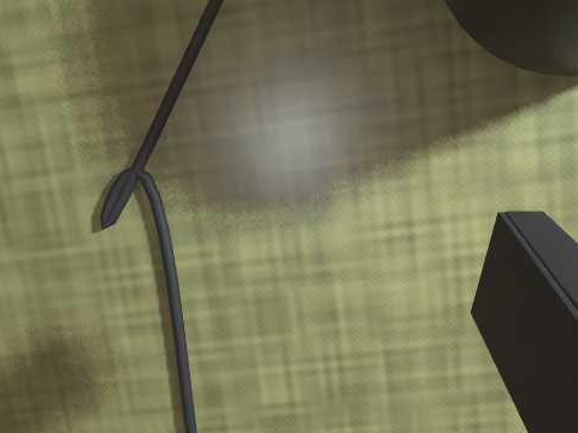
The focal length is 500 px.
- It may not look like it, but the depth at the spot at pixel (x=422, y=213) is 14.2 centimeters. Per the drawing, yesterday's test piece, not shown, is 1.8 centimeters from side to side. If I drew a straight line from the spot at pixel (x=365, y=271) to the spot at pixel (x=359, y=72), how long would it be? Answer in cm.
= 5.6
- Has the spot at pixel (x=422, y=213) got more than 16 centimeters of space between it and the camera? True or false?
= false
